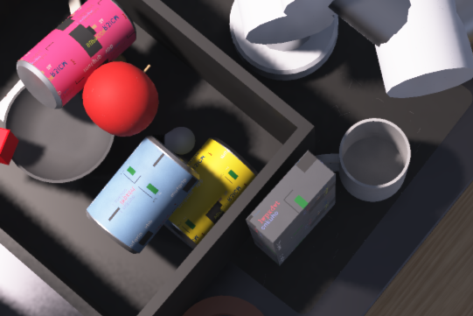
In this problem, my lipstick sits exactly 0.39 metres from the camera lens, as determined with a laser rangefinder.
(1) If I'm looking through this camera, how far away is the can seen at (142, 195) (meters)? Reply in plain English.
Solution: About 1.47 metres from the camera.
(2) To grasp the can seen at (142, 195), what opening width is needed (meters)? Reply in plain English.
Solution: I'd estimate 0.07 metres.
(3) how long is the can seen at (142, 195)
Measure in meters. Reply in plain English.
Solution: Maybe 0.11 metres.
